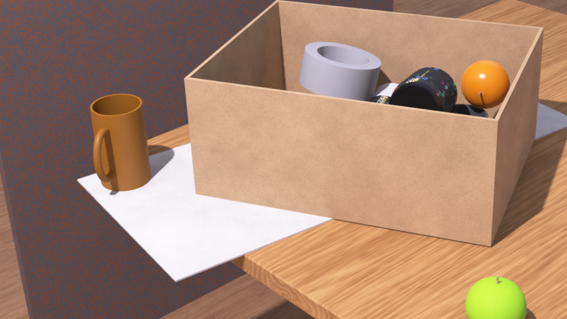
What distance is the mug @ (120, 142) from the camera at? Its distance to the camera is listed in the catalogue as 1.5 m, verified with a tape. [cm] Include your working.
Depth ≈ 150.0 cm (as stated)
No estimate is needed, so the answer is 150.0 cm.
